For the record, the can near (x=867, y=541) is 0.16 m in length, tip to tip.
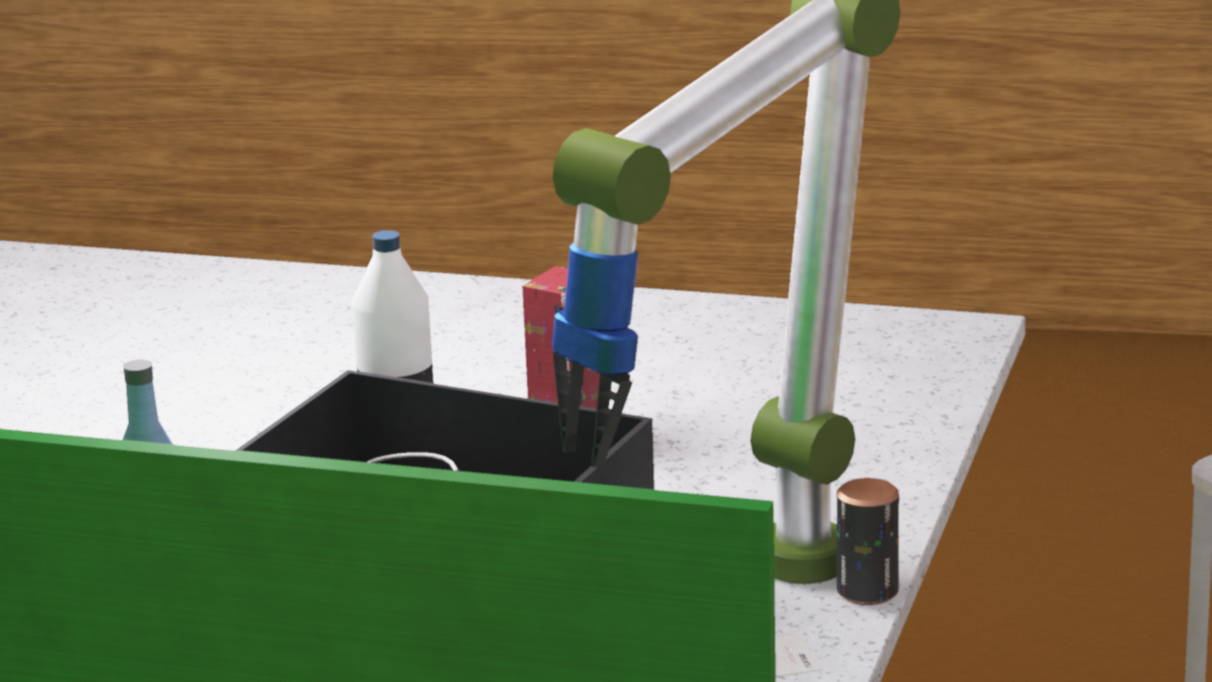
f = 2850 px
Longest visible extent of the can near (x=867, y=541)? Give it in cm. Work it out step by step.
Real span ≈ 16.0 cm, as given
Answer: 16.0 cm
